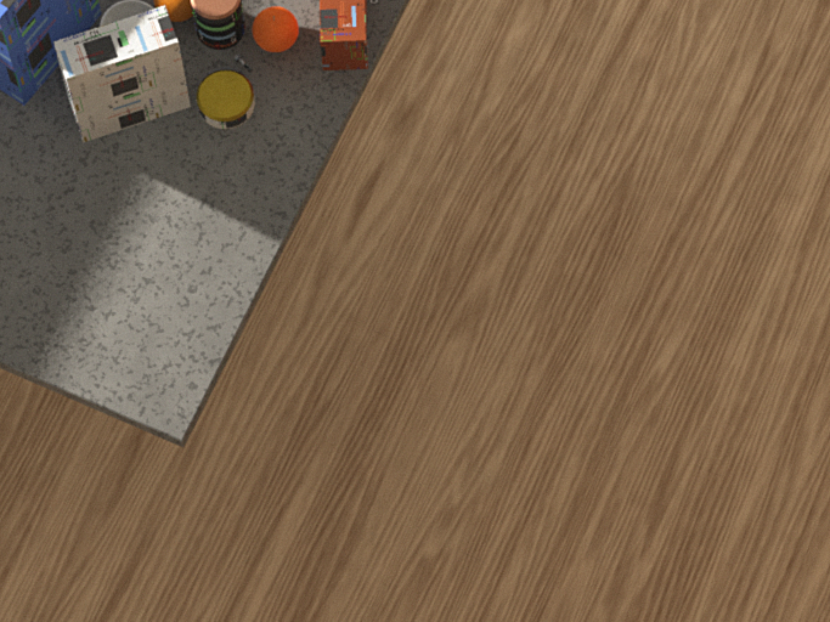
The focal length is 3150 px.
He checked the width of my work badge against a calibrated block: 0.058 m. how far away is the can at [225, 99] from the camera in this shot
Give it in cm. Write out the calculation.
Physical span ≈ 8.4 cm
Edge pixels: (197, 99), (254, 99)
Span in pixels = 254 − 197 = 57 px
Depth = focal length × physical span ÷ span in pixels = 3150 × 8.4 ÷ 57 = 464.2 cm
